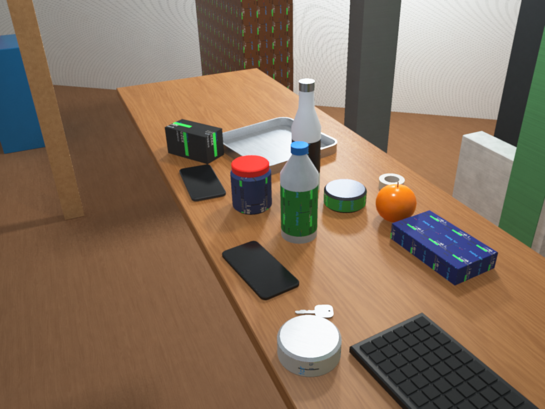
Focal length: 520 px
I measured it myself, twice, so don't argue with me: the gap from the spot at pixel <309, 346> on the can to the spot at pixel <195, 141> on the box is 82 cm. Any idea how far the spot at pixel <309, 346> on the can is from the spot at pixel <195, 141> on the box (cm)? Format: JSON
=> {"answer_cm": 82}
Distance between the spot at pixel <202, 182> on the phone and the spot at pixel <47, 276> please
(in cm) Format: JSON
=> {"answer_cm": 170}
